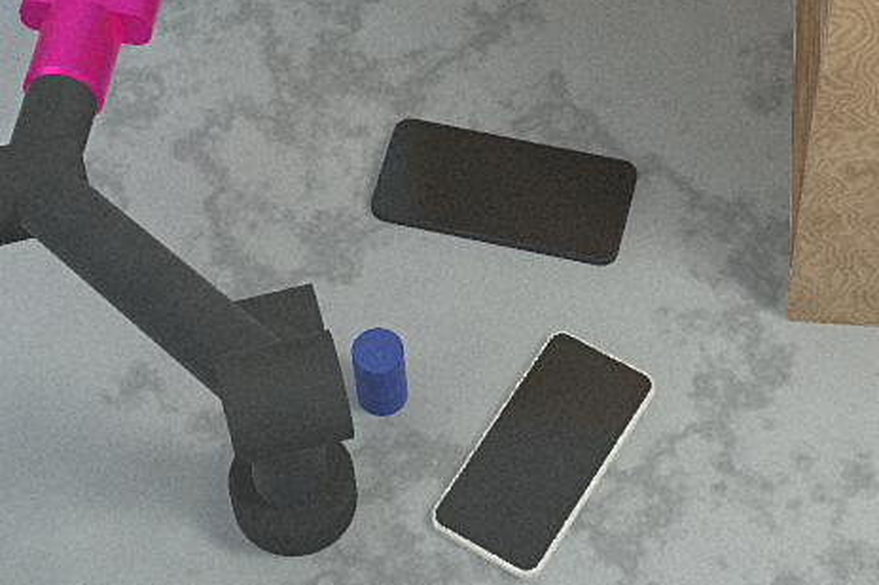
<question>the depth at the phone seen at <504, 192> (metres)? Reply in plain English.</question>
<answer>Approximately 1.7 m.</answer>
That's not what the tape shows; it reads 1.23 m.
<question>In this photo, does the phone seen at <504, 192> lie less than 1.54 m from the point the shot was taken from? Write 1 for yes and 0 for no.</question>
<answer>1</answer>
